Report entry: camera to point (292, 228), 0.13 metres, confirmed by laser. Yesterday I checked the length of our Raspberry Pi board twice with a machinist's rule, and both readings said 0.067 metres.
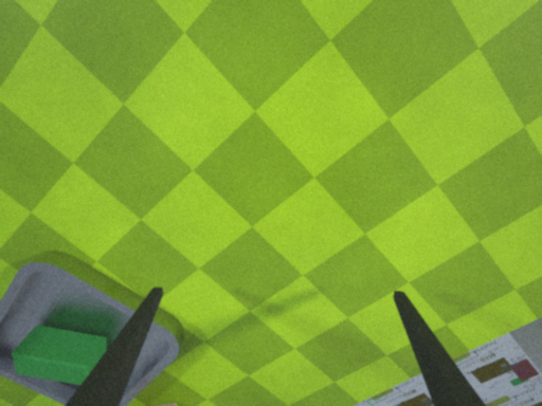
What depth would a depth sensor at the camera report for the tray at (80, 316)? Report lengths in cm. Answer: 15.4 centimeters
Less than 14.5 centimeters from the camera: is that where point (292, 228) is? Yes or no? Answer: yes
